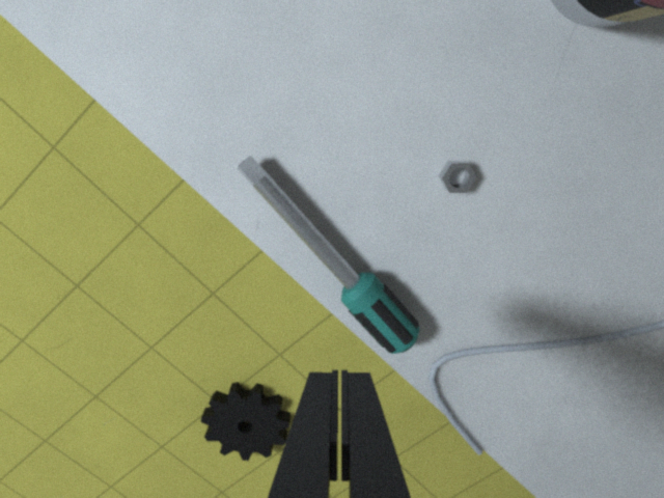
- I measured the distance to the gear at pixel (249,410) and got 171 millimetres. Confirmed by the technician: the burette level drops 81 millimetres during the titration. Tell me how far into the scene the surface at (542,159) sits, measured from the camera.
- 140 millimetres
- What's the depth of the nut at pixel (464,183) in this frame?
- 140 millimetres
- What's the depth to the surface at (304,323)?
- 163 millimetres
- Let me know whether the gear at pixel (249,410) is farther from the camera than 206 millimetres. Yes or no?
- No
